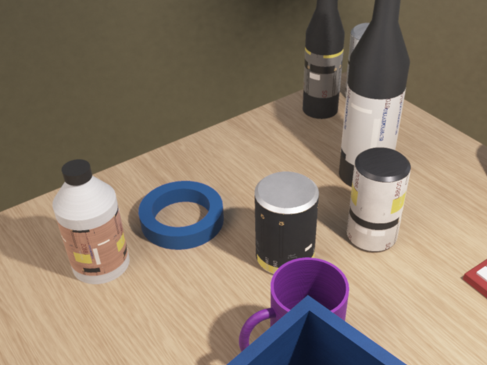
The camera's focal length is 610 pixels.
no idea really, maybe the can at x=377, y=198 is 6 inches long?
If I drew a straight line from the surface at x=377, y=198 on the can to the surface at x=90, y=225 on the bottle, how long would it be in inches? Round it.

13 inches.

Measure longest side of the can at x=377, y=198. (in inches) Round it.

5 inches.

